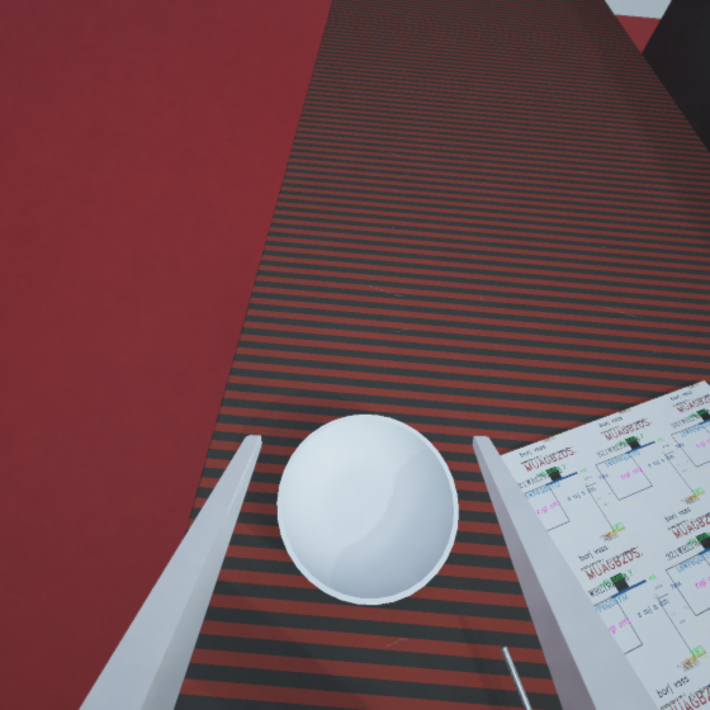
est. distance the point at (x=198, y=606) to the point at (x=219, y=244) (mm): 1740
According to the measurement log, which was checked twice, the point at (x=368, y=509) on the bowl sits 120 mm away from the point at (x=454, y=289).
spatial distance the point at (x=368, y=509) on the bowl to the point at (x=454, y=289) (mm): 120
